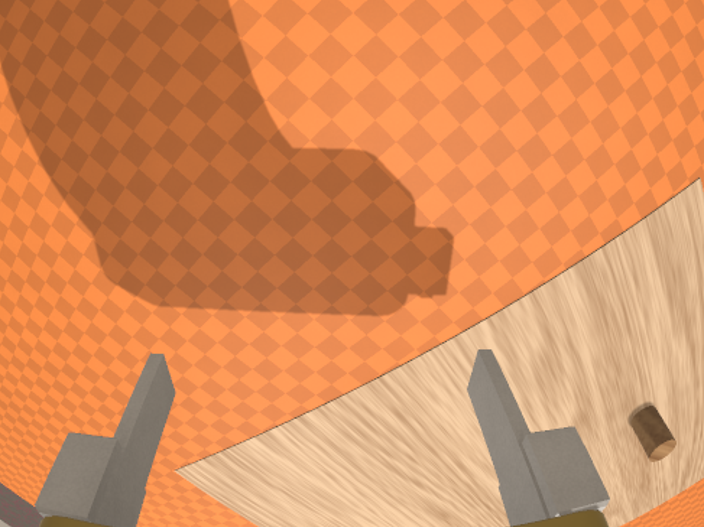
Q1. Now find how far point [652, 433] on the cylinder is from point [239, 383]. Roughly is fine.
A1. about 0.23 metres

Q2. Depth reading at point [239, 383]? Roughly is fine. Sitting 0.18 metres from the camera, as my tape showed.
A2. 0.18 metres

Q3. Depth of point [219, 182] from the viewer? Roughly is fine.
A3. about 0.14 metres

